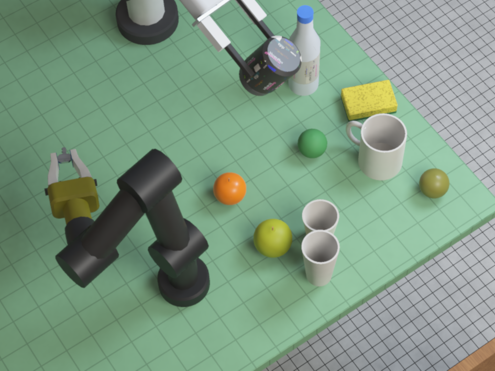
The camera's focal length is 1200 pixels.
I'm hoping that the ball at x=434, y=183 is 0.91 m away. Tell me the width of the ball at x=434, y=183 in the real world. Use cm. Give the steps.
Distance ≈ 221.9 cm
Edges: (423, 172), (444, 193)
Span in the image = sqrt((444 - 423)^2 + (193 - 172)^2) = 30 px
Physical span = distance * span in the image / focal length = 221.9 * 30 / 1200 = 5.5 cm
